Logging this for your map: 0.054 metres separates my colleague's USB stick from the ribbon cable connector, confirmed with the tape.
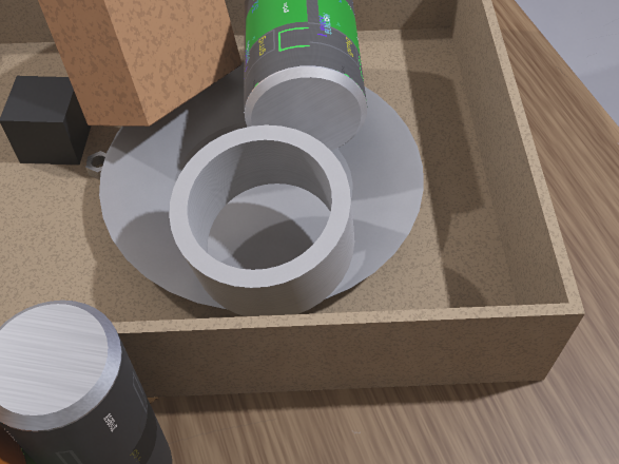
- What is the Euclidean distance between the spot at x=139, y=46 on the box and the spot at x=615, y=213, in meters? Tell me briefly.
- roughly 0.314 metres
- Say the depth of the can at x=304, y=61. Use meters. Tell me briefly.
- I'd say 0.419 metres.
